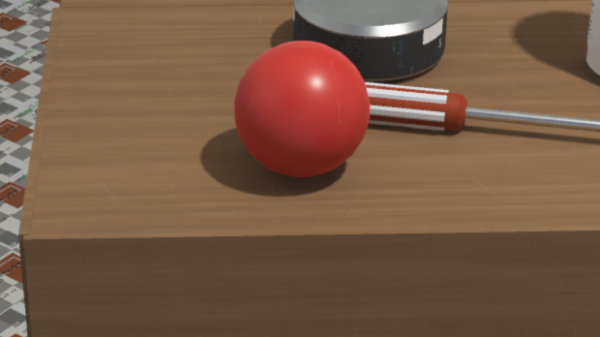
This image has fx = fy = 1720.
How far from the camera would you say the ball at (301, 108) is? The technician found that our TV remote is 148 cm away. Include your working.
Real size ≈ 6.5 cm
Edges: (234, 108), (369, 108)
Size in pixels = 369 - 234 = 135 px
Distance from the camera = focal length · real size / size in pixels = 1720 · 6.5 / 135 = 82.8 cm
